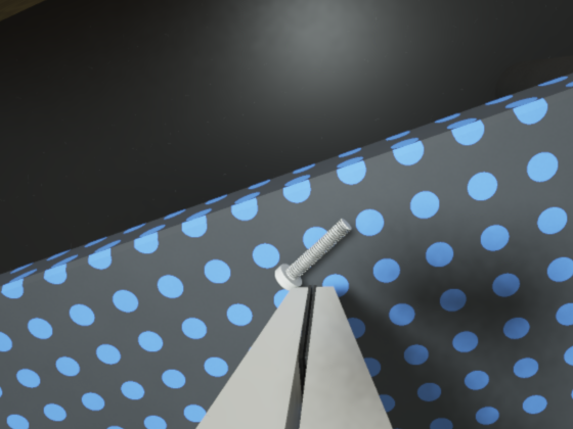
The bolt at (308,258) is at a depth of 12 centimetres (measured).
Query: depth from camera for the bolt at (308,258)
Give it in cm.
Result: 12 centimetres
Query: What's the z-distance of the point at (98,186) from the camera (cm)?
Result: 80.7 centimetres
